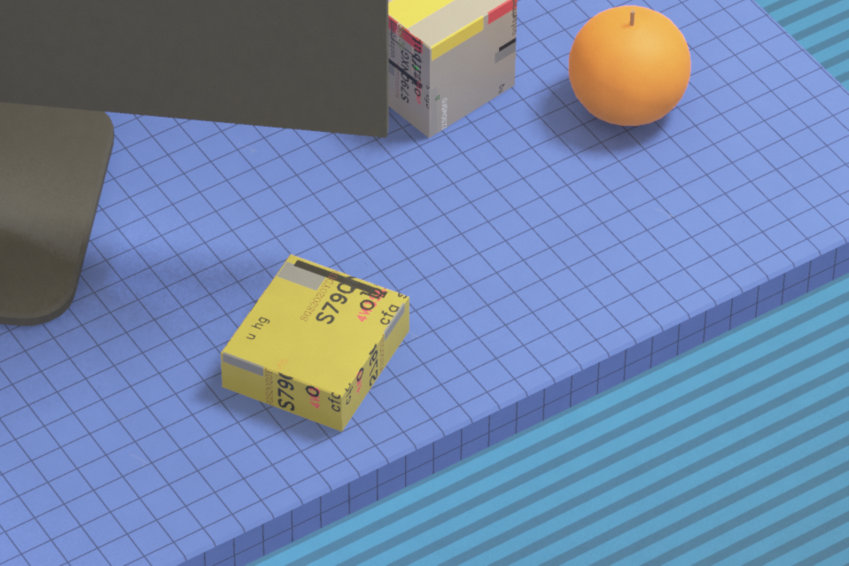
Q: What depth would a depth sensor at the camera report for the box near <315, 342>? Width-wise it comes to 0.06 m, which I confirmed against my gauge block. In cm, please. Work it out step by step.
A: Actual size = 6.0 cm (your figure)
Edge pixels: (247, 316), (384, 367)
Size in the image = √((384 - 247)² + (367 - 316)²) = 146 px
Focal length ≈ 4070 px
Distance from the camera = focal length × actual size / size in the image = 4070 × 6.0 / 146 = 167.3 cm
